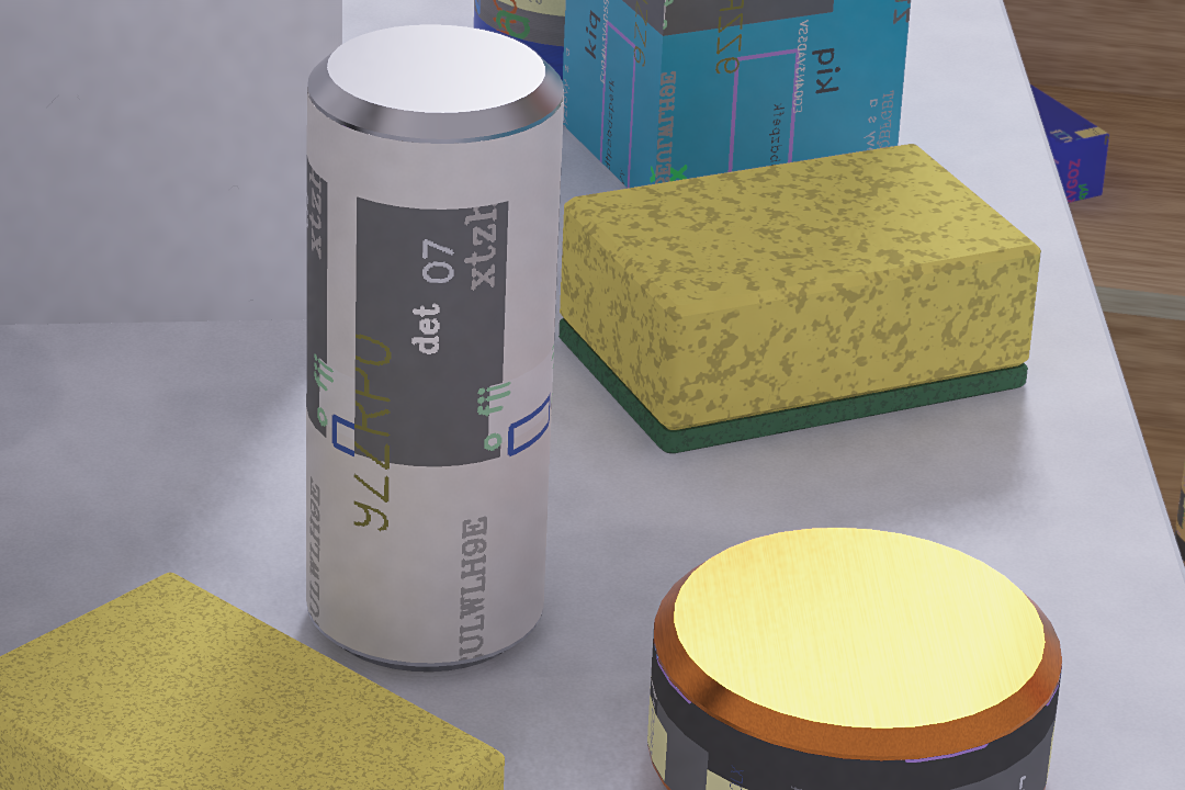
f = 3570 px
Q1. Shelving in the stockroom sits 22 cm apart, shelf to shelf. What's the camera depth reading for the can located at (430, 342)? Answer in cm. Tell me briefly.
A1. About 73.8 cm from the camera.

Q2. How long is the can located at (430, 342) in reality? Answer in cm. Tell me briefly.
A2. Estimated 14 cm.

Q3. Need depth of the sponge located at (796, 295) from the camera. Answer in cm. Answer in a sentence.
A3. The camera is 86.3 cm from the sponge located at (796, 295).

